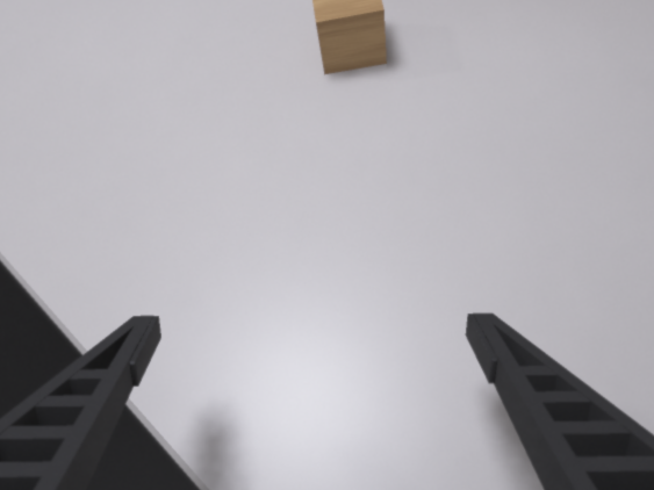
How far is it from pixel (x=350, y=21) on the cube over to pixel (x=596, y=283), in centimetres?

12.5cm

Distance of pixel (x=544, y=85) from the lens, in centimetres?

21.7cm

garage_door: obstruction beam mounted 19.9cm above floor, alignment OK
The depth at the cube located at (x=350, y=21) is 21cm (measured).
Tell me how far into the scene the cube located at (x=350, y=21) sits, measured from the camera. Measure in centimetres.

21cm

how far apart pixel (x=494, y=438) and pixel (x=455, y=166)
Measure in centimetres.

9.1cm

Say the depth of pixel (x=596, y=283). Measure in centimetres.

17.1cm

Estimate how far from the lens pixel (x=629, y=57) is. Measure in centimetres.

21.5cm

